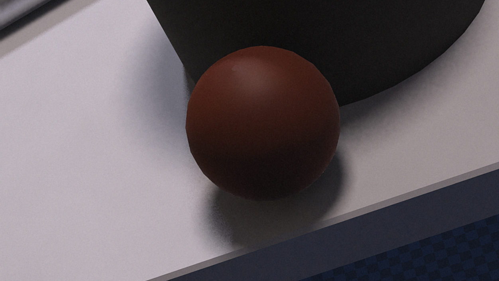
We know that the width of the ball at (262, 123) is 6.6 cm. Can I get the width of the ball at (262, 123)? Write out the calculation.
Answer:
Actual size ≈ 6.6 cm, as given
So the width is 6.6 cm.
